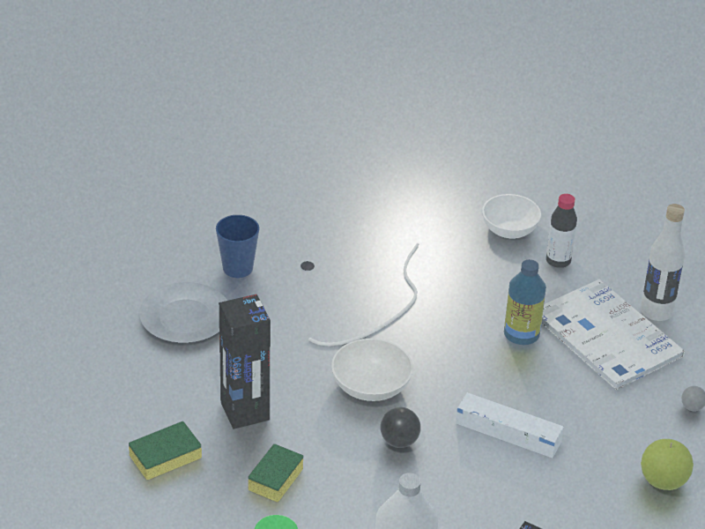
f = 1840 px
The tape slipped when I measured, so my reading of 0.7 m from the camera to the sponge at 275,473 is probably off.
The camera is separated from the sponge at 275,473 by 2.9 m.
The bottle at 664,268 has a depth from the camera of 3.2 m.
